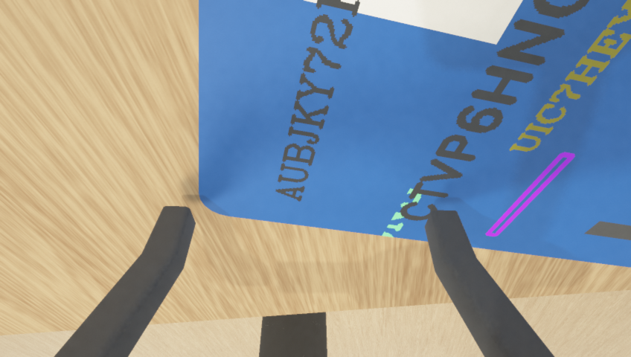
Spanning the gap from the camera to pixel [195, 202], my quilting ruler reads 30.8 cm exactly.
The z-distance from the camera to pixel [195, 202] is 30.8 cm.
